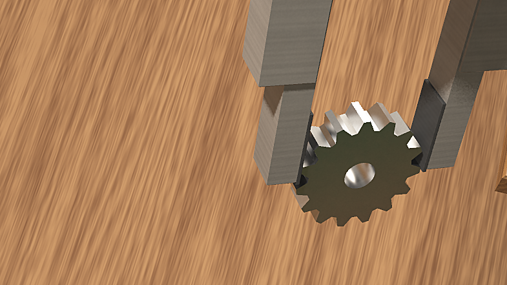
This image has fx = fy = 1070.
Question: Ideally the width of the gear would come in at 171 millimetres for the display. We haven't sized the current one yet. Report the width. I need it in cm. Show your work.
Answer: Distance ≈ 44.3 cm
Endpoints: (294, 193), (412, 132)
Span in pixels = √((412 − 294)² + (193 − 132)²) = 133 px
Real span = distance × span in pixels ÷ focal length = 44.3 × 133 ÷ 1070 = 5.5 cm
